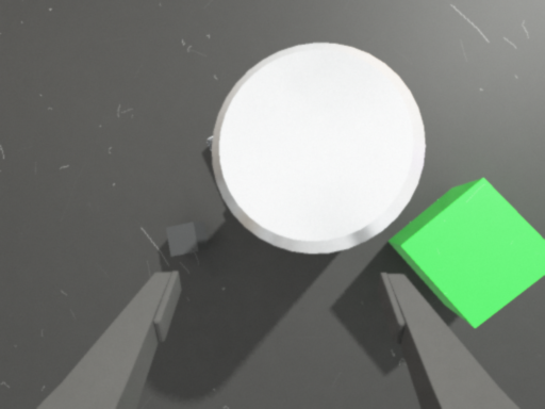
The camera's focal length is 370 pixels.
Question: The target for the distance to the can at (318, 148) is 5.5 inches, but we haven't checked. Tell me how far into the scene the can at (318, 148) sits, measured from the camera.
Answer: 4.4 inches

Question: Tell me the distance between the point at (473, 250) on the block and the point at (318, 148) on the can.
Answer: 4.1 inches

